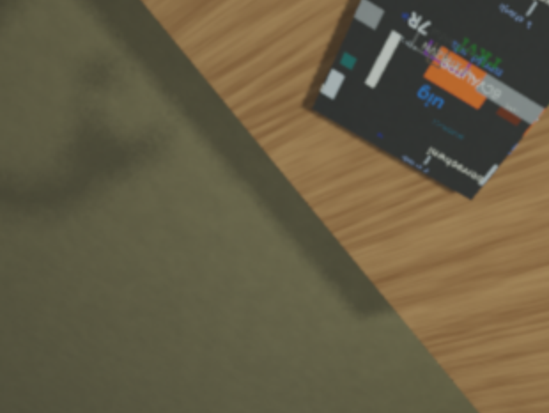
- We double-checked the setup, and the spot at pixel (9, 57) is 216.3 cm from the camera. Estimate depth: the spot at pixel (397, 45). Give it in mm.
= 403
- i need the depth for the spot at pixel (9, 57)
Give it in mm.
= 2163
